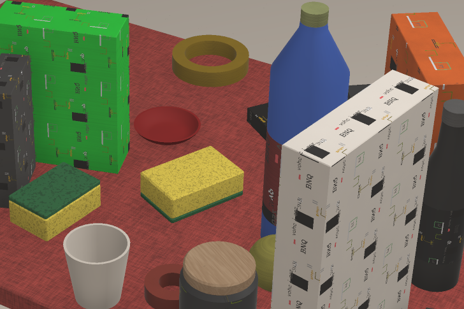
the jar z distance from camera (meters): 1.37
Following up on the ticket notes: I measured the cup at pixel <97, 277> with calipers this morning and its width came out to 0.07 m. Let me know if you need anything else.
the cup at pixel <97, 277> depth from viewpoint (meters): 1.53
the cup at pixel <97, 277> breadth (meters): 0.07
